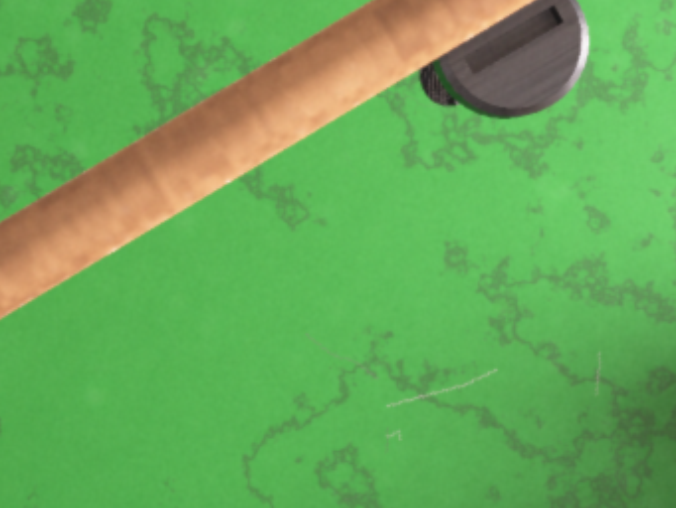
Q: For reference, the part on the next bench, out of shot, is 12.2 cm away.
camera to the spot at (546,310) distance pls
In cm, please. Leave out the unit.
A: 61.9
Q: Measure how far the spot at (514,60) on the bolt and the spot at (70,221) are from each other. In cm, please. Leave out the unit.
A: 9.8
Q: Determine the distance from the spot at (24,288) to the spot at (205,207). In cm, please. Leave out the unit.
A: 34
